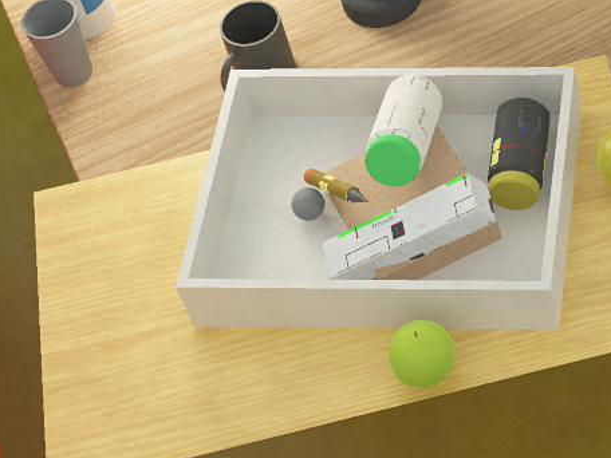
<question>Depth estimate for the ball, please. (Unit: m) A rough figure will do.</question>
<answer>about 2.2m</answer>
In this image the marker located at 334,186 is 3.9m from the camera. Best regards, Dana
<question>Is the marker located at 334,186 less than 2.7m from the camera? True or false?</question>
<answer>false</answer>
